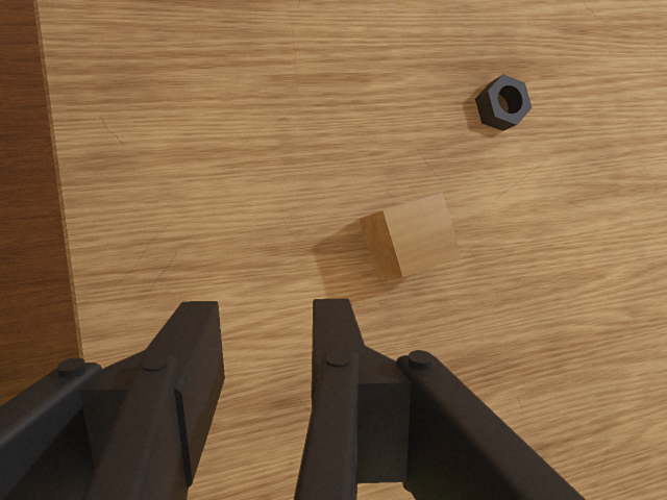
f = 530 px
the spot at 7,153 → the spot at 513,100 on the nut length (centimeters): 90
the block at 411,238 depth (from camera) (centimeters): 25
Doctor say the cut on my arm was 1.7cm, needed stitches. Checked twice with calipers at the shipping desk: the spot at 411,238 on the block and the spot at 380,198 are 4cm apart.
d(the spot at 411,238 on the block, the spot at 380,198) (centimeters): 4
